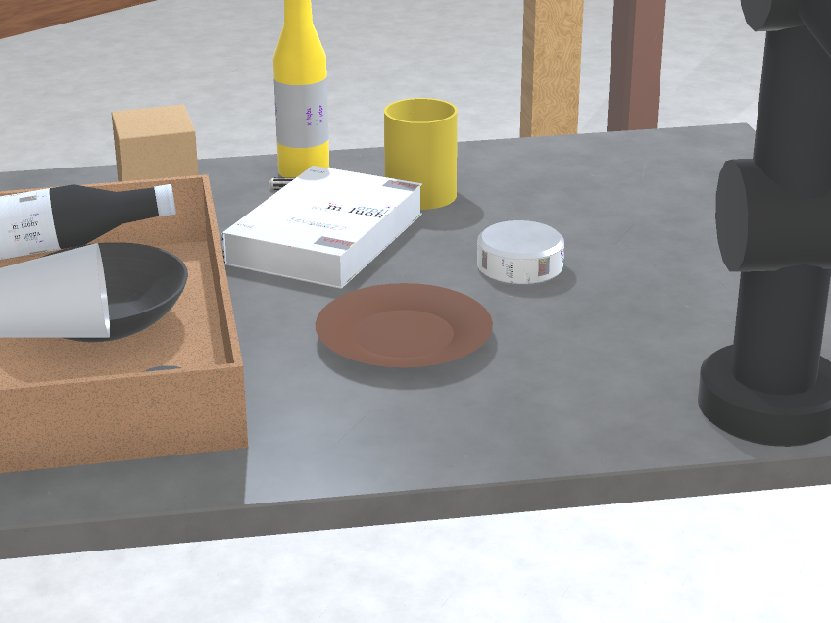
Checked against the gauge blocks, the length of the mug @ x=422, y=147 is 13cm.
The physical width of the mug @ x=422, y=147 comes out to 7.9cm.
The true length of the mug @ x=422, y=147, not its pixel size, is 13cm.
